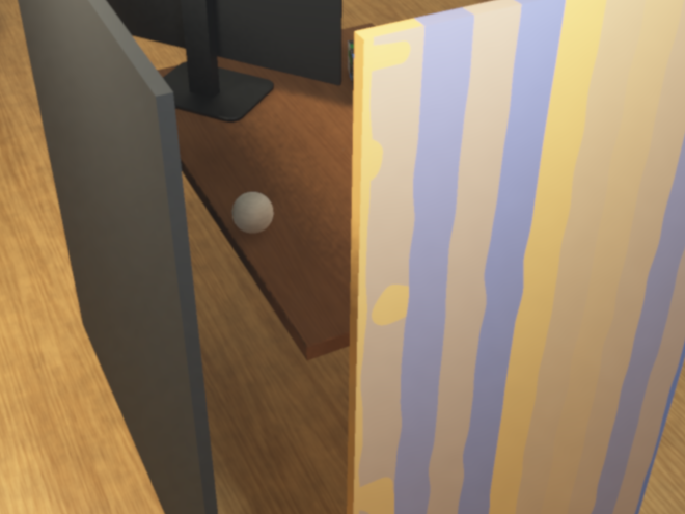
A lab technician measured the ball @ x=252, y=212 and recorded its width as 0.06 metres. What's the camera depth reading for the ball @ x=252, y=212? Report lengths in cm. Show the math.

True size = 6.0 cm (from the question)
Edge pixels: (233, 212), (272, 212)
Size in the image = 272 - 233 = 39 px
Focal length ≈ 1000 px
Distance from the camera = focal length · true size / size in the image = 1000 · 6.0 / 39 = 153.8 cm
